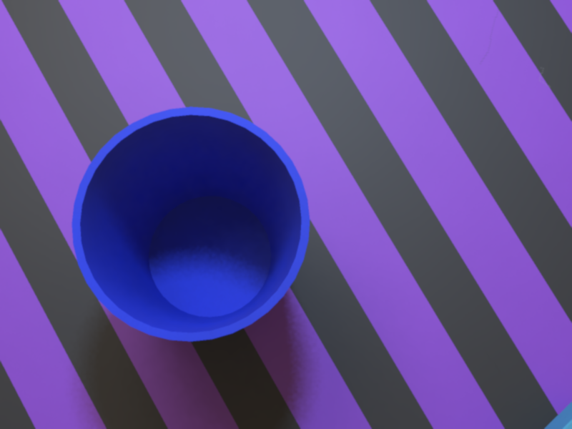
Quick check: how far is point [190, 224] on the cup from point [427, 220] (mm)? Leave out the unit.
106

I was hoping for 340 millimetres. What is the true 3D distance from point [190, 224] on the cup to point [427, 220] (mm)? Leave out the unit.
106

